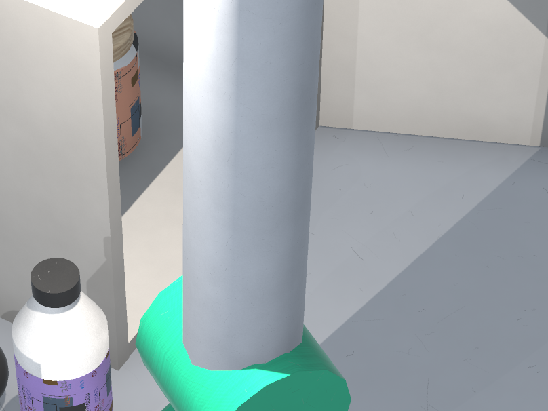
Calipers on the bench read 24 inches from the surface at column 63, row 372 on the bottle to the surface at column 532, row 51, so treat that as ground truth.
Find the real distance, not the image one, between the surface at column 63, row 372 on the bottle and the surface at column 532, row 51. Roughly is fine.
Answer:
24 inches
